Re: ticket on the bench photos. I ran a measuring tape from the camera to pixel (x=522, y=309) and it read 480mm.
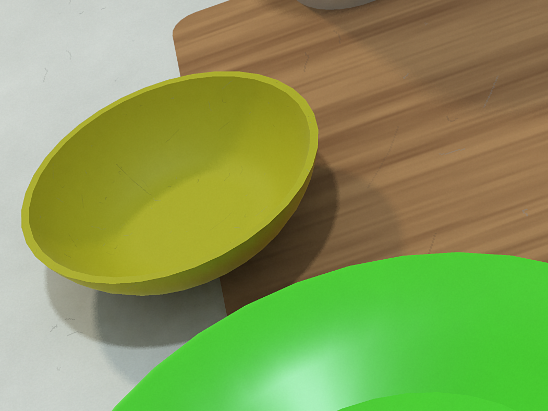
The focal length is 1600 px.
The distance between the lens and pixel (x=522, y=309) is 480mm.
